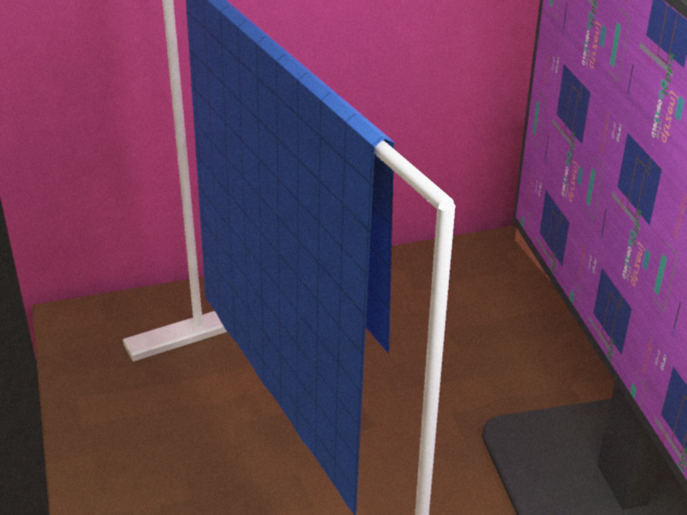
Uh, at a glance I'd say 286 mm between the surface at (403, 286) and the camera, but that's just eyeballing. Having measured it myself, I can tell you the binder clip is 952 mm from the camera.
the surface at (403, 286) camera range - 1188 mm.
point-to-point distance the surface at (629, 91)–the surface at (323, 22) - 406 mm.
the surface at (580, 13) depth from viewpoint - 848 mm.
